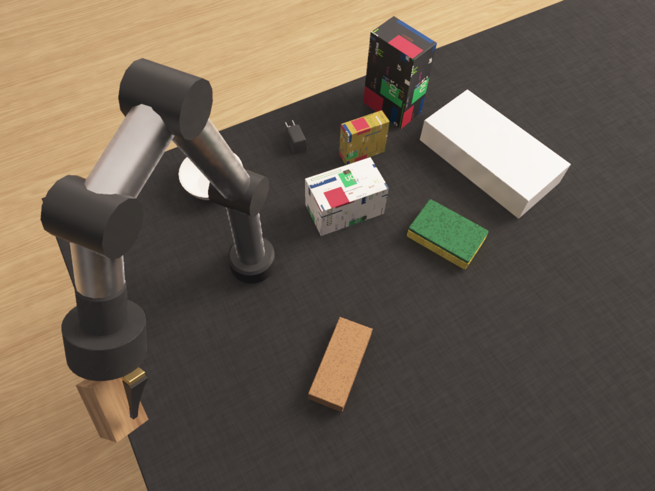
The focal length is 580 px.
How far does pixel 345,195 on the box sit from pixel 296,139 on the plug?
approximately 17 centimeters
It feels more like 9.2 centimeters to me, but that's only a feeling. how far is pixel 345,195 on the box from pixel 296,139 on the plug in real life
approximately 17 centimeters
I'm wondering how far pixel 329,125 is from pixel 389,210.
approximately 20.8 centimeters
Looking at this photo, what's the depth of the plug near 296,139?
approximately 97.9 centimeters
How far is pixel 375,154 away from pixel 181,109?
approximately 58.1 centimeters
